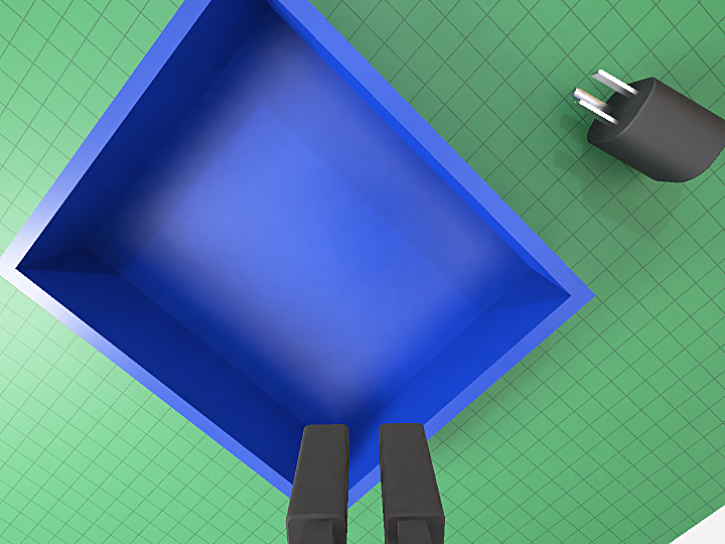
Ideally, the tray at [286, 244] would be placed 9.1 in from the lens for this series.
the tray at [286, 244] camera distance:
8.3 in
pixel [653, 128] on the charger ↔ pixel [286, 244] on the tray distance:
6.4 in
